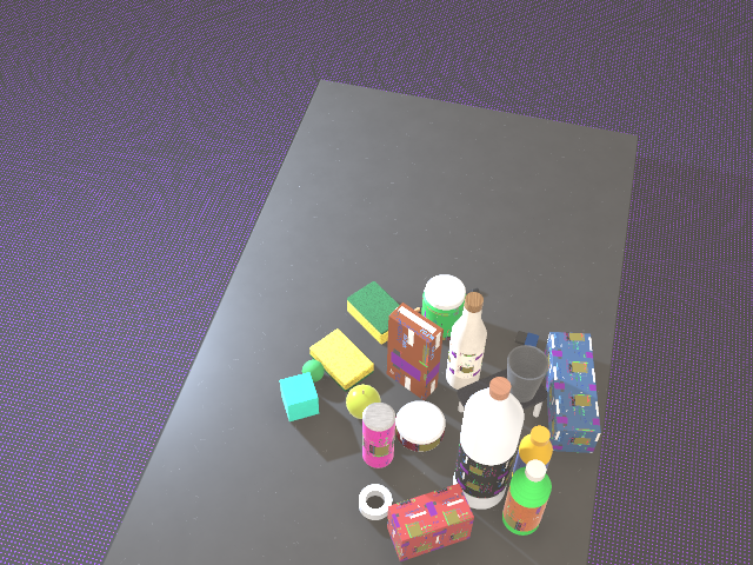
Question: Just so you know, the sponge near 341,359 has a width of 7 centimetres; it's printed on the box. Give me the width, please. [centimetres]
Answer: 7 centimetres

